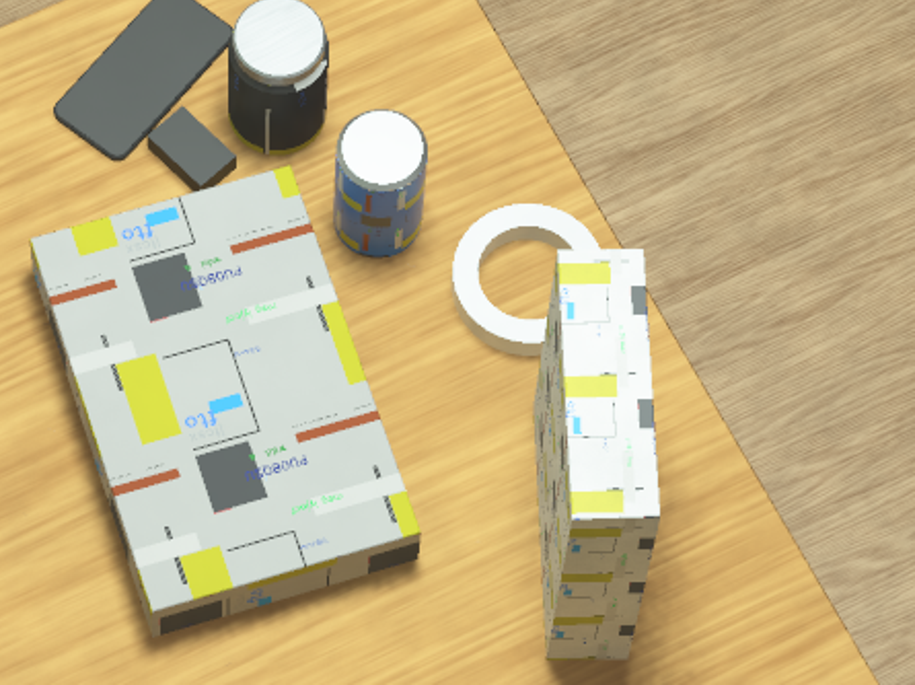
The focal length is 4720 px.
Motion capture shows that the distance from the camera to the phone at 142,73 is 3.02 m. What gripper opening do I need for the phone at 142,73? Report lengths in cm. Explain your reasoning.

Depth ≈ 302.0 cm (from the question)
Opposite edges: (112, 44), (176, 102)
Span in the image = √((176 − 112)² + (102 − 44)²) = 86 px
True span = depth × span in the image ÷ focal length = 302.0 × 86 ÷ 4720 = 5.5 cm
